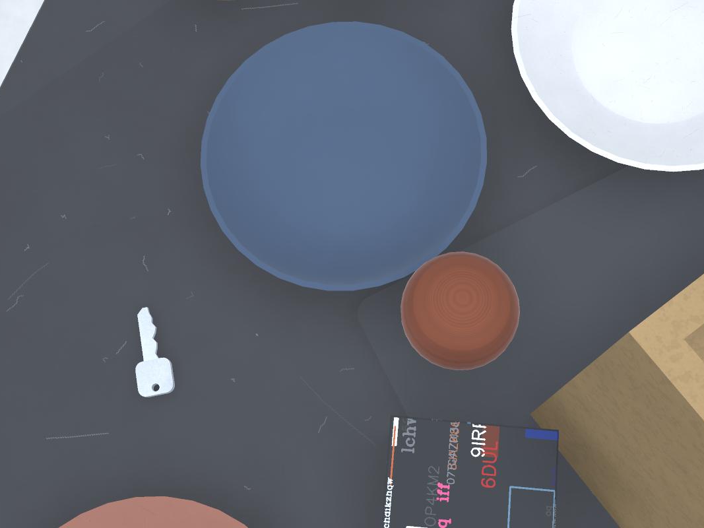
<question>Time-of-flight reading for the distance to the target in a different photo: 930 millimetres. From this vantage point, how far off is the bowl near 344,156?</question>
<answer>Around 506 millimetres.</answer>
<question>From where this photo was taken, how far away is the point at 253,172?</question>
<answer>Around 502 millimetres.</answer>
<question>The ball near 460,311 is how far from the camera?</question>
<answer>Around 426 millimetres.</answer>
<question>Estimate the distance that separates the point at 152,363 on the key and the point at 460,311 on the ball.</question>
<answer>Around 164 millimetres.</answer>
